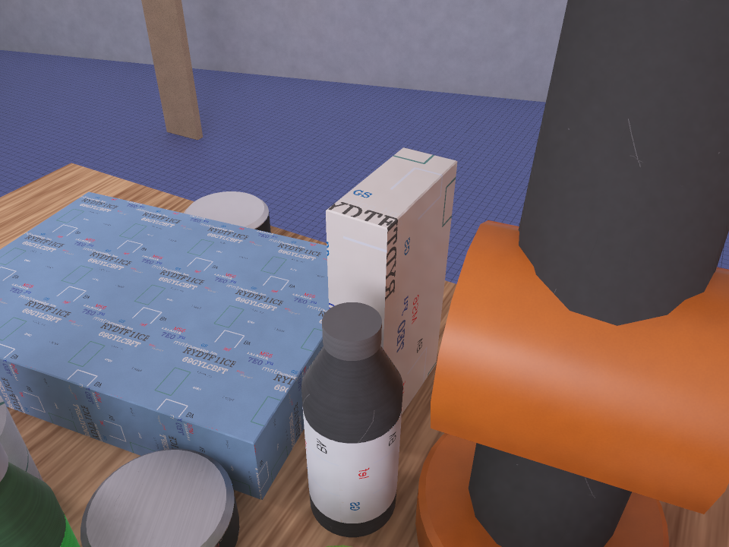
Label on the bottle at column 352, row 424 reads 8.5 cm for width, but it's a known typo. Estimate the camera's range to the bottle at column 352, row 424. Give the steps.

Physical size ~ 5.2 cm
Edge pixels: (304, 419), (400, 419)
Apparent size = 400 - 304 = 96 px
Focal length ~ 620 px
Distance = focal length * physical size / apparent size = 620 * 5.2 / 96 = 33.6 cm
